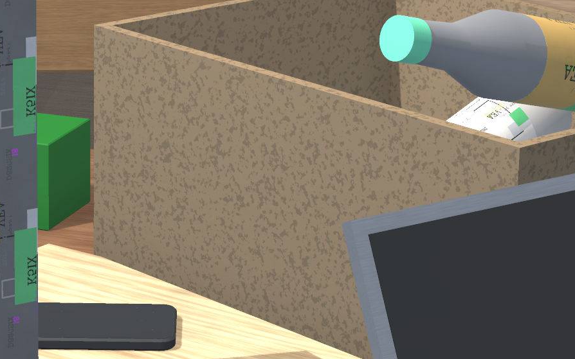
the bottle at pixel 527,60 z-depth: 165 centimeters
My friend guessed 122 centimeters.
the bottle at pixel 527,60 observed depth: 165 centimeters
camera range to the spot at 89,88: 574 centimeters
